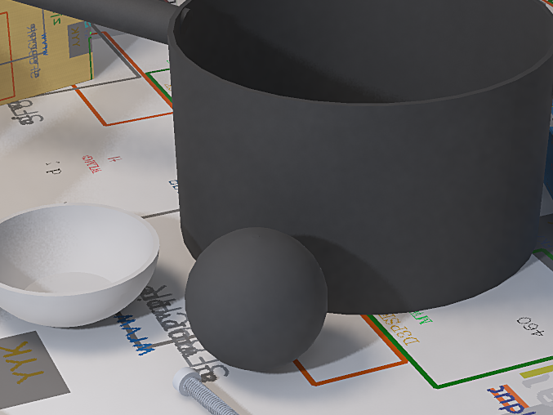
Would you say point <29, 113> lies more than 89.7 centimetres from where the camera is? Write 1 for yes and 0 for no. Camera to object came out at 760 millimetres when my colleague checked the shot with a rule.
0
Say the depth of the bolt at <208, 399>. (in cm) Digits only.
54.4
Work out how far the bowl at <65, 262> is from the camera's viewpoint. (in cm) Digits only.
62.8
